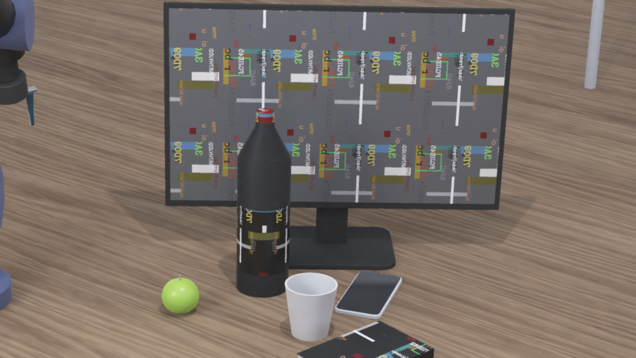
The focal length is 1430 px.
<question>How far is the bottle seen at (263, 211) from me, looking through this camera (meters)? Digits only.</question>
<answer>2.31</answer>
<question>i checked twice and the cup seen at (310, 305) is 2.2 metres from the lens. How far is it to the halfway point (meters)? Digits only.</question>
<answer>1.1</answer>
